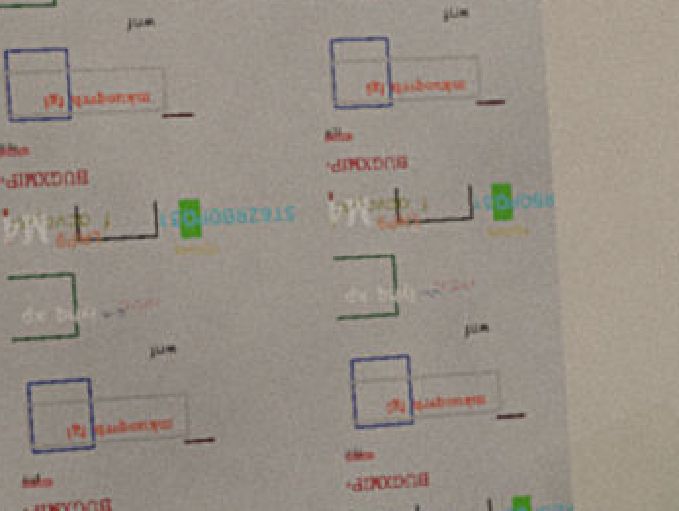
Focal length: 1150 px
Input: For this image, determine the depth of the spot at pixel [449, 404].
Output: 25 centimeters
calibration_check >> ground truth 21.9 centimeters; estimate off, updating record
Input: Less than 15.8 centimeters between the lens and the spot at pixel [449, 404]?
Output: No
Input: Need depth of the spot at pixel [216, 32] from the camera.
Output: 21.5 centimeters
